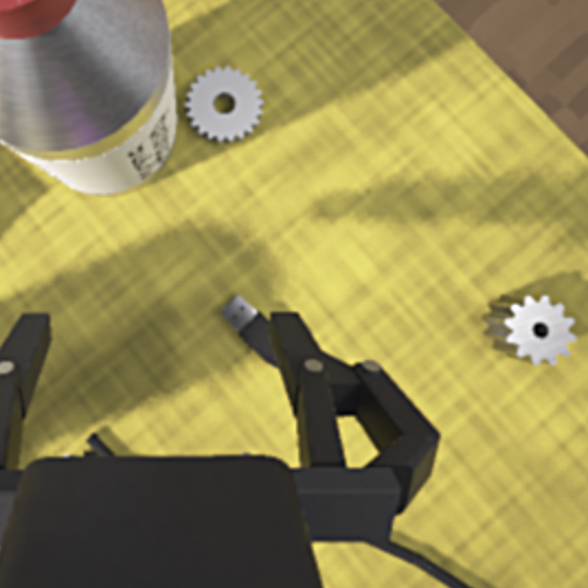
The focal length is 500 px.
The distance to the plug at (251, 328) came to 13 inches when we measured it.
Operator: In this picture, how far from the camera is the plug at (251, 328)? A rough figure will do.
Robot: 13 inches
